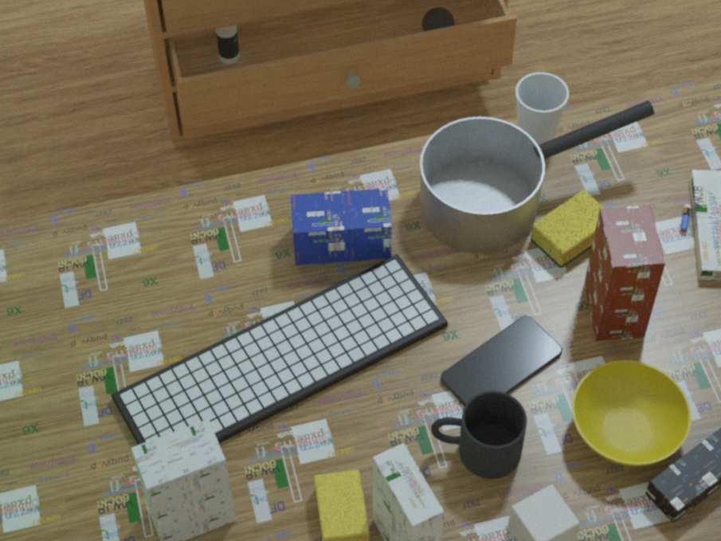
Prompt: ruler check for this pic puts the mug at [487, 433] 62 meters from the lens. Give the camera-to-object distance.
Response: About 1.86 meters, going by the photo. Is 62 meters a typo?

